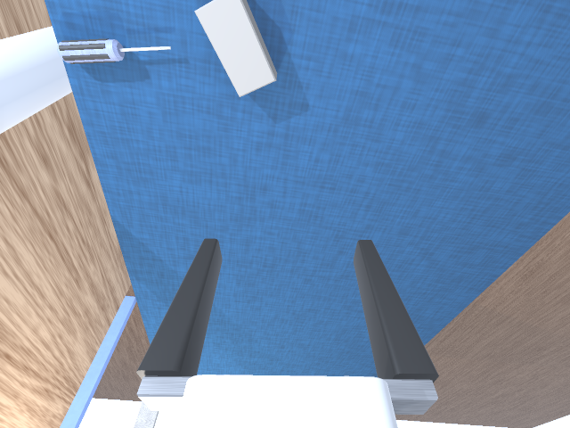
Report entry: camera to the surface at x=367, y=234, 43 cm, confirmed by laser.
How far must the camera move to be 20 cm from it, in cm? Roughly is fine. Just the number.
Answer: 23
